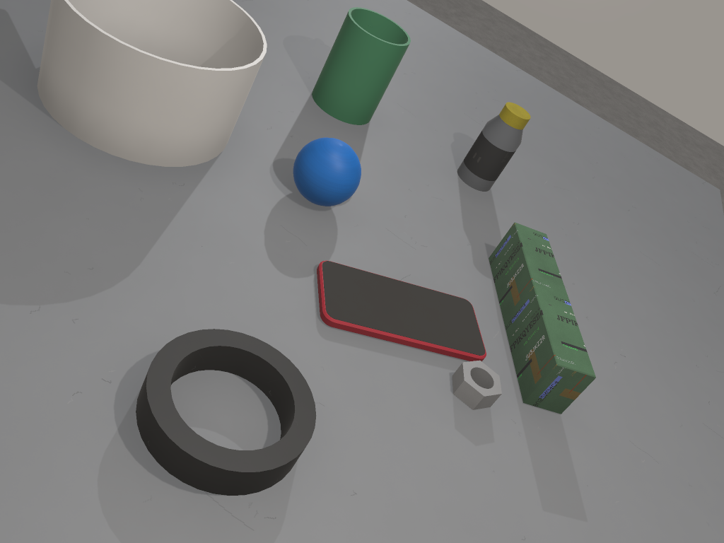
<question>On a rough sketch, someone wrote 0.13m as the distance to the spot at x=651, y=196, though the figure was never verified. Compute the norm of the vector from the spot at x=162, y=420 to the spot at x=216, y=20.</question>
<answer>~0.414m</answer>
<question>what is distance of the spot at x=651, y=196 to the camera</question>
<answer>~1.04m</answer>
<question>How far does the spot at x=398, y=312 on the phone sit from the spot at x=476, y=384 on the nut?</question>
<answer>~0.085m</answer>
